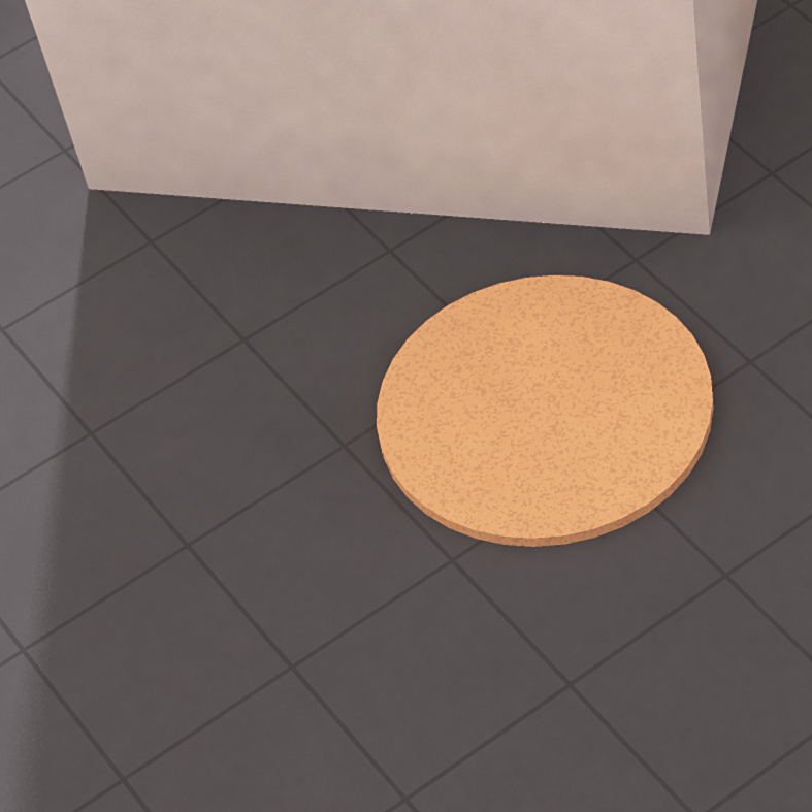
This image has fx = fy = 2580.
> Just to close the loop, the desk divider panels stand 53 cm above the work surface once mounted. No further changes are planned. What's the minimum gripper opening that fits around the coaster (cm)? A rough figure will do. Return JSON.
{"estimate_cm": 10}
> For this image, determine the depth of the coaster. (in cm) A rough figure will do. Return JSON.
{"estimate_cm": 74}
